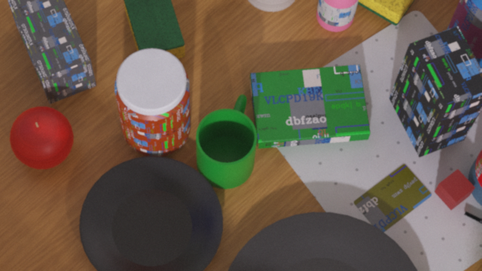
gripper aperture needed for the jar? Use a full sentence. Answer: The span of the jar from edge to edge is 0.08 metres.
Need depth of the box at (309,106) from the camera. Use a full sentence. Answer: Measured from the camera, the box at (309,106) is 1.4 metres away.
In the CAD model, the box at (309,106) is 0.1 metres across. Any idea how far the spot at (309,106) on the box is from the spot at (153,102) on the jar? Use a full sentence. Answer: The spot at (309,106) on the box and the spot at (153,102) on the jar are 0.23 metres apart.
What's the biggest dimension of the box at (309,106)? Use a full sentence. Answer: The true length of the box at (309,106), not its pixel size, is 0.14 metres.
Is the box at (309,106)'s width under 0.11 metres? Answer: yep
